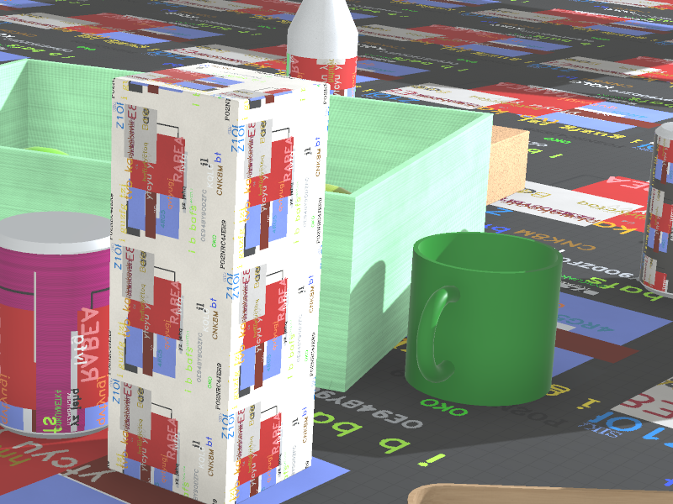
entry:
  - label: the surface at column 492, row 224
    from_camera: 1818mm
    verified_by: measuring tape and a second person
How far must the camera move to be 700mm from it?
Going by the figure you gave, it's 1118mm.
